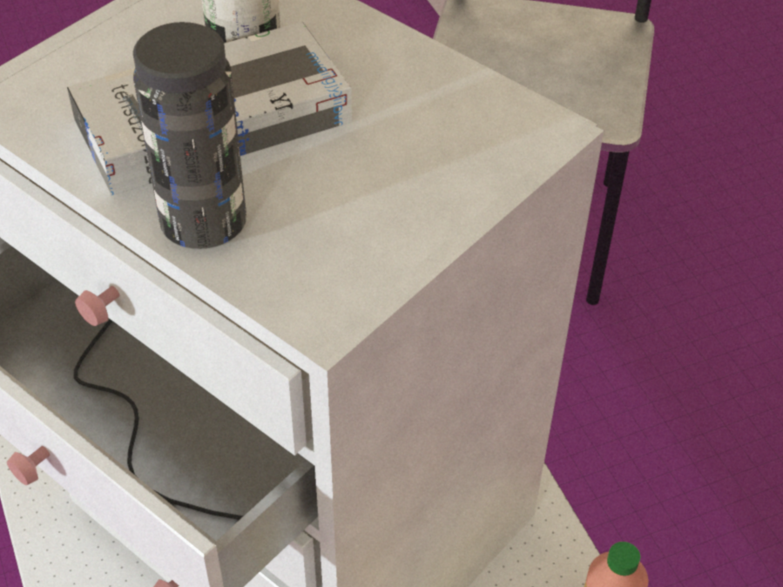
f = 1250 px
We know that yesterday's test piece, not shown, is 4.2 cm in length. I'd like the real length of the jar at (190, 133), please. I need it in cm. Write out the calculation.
Distance from the camera ~ 82.6 cm
Edge pixels: (173, 23), (210, 246)
Size in pixels = sqrt((210 - 173)**2 + (246 - 23)**2) = 226 px
Physical size = distance from the camera * size in pixels / focal length = 82.6 * 226 / 1250 = 14.9 cm
